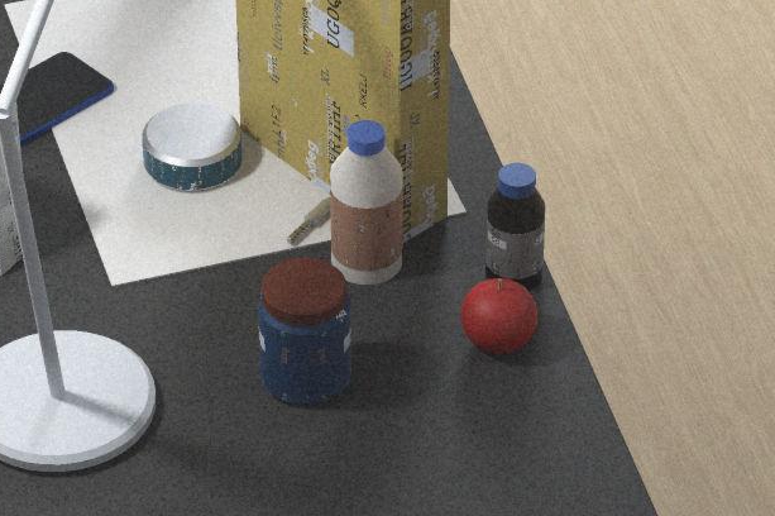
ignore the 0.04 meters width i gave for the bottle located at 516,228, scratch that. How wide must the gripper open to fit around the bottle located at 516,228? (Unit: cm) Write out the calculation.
Depth: about 265.9 cm
Edges: (486, 225), (544, 227)
Span in the image = sqrt((544 - 486)^2 + (227 - 225)^2) = 58 px
Focal length: about 3290 px
Real span = depth * span in the image / focal length = 265.9 * 58 / 3290 = 4.7 cm
